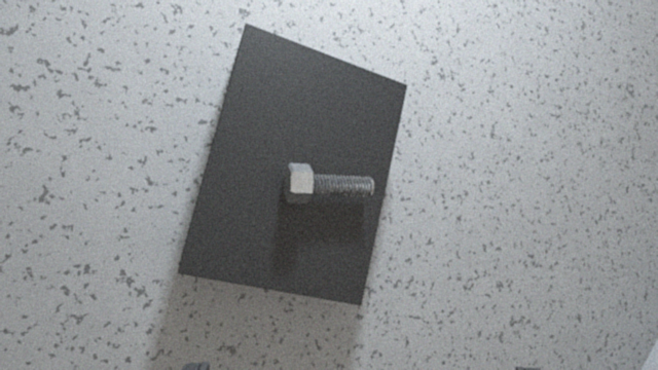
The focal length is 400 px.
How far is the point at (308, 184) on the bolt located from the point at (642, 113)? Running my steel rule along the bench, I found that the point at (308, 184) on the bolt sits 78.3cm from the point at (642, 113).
78.3cm
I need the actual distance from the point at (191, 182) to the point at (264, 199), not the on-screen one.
12.1cm
